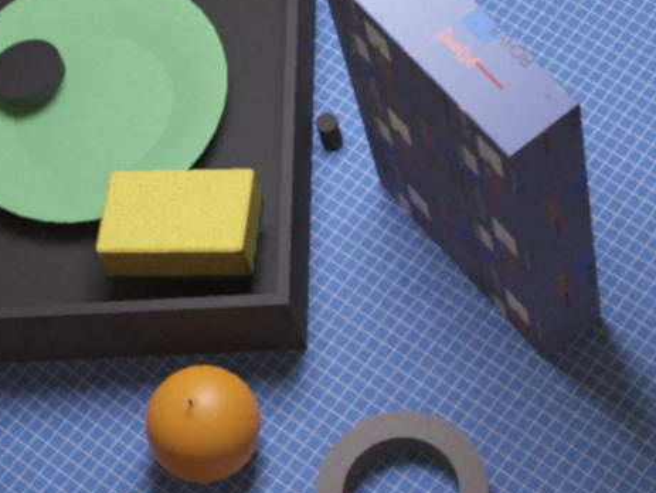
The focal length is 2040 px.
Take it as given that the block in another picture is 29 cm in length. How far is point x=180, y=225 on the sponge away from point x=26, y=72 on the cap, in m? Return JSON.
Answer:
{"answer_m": 0.207}
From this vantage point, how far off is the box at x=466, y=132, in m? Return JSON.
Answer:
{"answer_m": 1.151}
